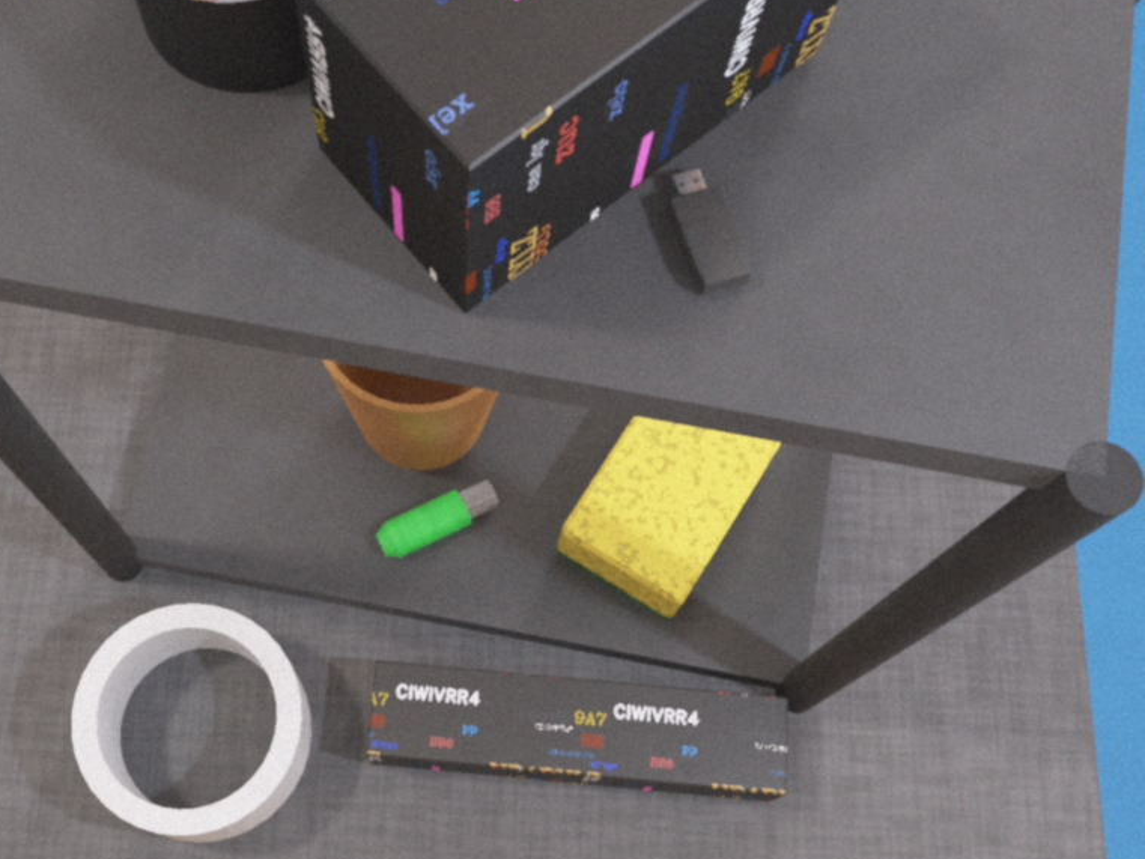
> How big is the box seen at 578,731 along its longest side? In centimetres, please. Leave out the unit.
17.5
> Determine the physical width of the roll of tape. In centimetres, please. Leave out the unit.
10.1
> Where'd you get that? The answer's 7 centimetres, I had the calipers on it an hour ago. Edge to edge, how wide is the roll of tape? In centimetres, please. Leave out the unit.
7
